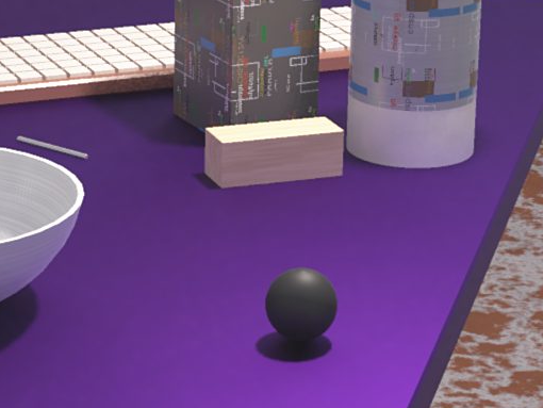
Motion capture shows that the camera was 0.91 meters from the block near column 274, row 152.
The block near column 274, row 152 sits 0.91 meters from the camera.
